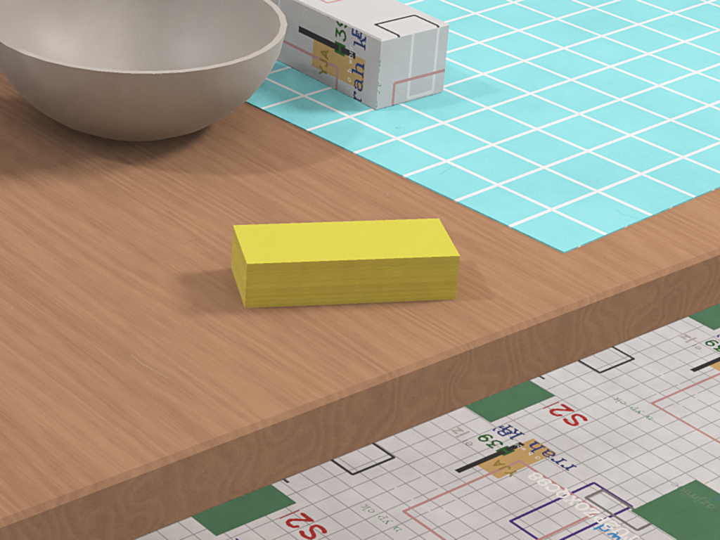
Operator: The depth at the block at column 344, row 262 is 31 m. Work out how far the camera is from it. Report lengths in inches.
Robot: It looks closer to 31 inches, so I'd double-check that 31 m.
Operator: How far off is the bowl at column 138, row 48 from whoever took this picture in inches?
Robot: 38.8 inches
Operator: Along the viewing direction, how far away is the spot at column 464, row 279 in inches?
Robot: 32.3 inches
